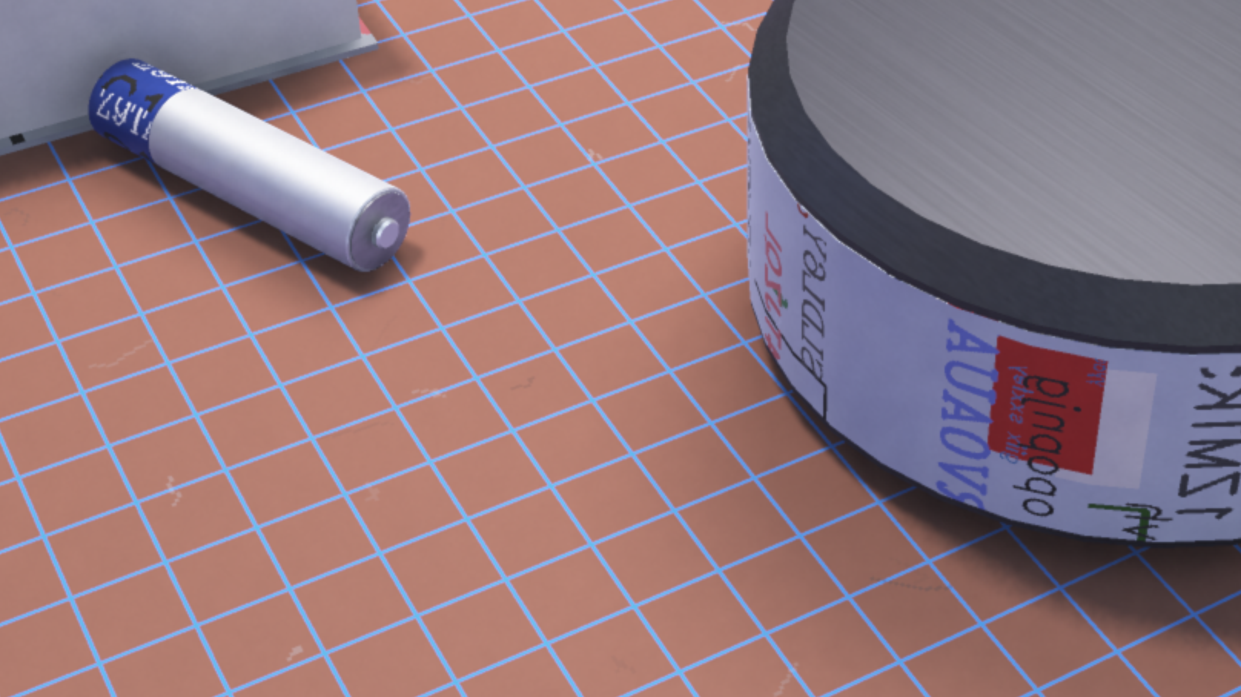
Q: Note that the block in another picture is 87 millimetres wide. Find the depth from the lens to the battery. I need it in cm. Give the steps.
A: True size ≈ 1.0 cm
Edges: (229, 201), (268, 124)
Size in the image = √((268 − 229)² + (201 − 124)²) = 86 px
Focal length ≈ 2200 px
Depth = focal length × true size / size in the image = 2200 × 1.0 / 86 = 25.6 cm
